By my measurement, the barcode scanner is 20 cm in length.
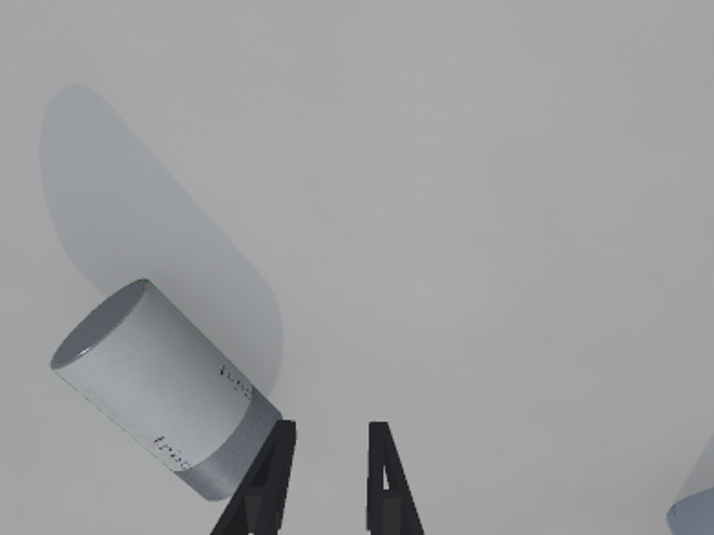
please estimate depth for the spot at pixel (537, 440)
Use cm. 21 centimeters
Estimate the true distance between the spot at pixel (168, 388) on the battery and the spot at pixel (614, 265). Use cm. 12.7 centimeters
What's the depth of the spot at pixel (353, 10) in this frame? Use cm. 13.6 centimeters
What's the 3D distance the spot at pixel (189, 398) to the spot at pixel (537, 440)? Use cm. 11.7 centimeters
